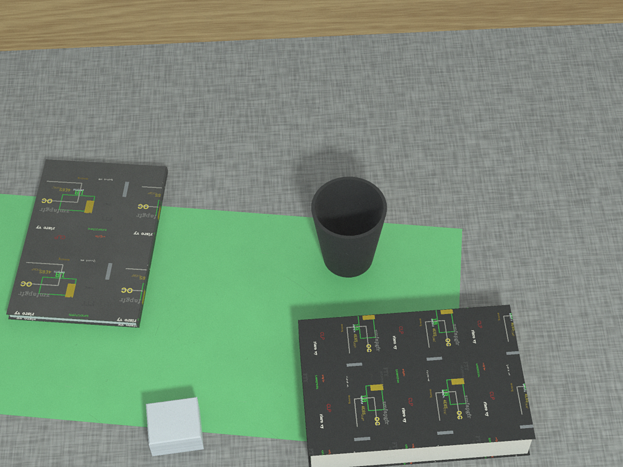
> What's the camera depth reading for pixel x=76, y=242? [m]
Roughly 1.097 m.
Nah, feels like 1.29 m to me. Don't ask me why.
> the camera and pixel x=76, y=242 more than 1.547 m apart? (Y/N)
N.
